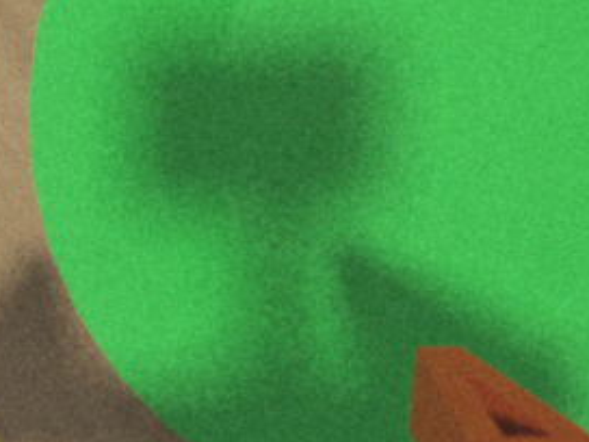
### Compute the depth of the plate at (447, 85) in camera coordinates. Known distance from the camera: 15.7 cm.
15.7 cm

